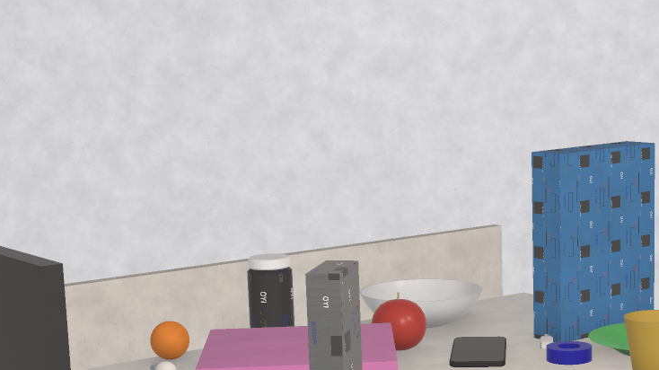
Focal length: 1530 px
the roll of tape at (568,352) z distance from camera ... 2.05 m
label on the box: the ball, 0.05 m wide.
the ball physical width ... 0.05 m
